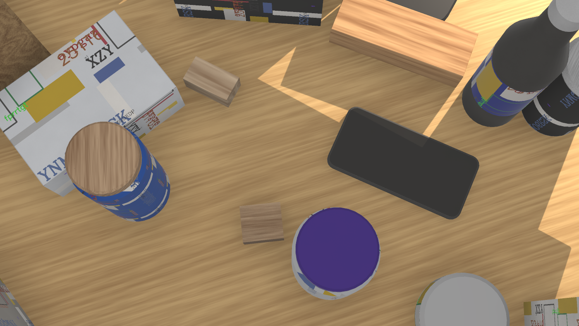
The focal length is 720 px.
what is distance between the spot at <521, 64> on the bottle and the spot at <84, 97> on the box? 40.2 centimeters
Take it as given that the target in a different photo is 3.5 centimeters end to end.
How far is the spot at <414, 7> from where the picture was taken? 76.6 centimeters
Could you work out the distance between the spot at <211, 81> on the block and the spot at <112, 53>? 10.2 centimeters
